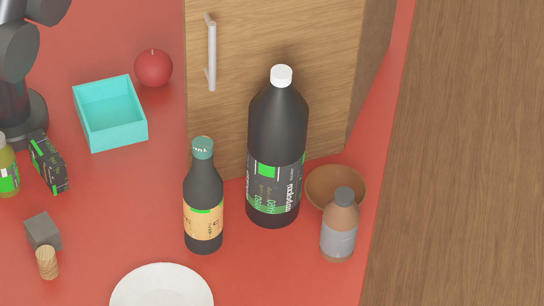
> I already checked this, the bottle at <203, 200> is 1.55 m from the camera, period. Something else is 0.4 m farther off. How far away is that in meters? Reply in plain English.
It works out to 1.95 m.
